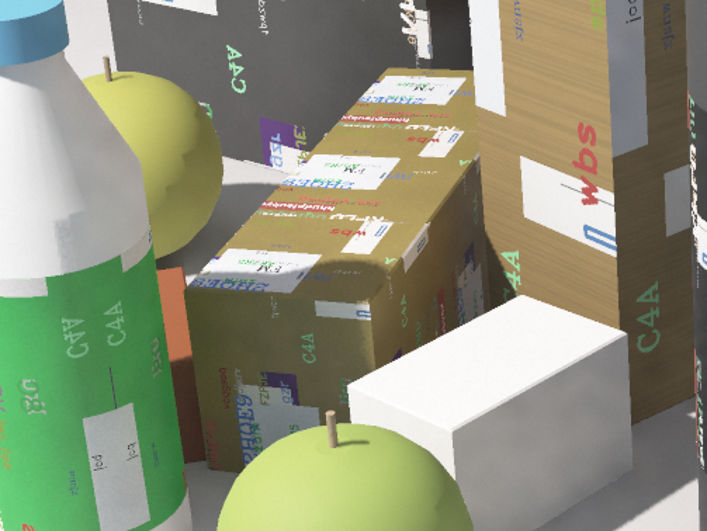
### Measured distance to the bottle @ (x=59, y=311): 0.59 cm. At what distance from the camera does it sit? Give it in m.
0.59 cm can't be right. It looks like about 0.588 m.

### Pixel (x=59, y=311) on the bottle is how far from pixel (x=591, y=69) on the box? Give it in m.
0.18 m.

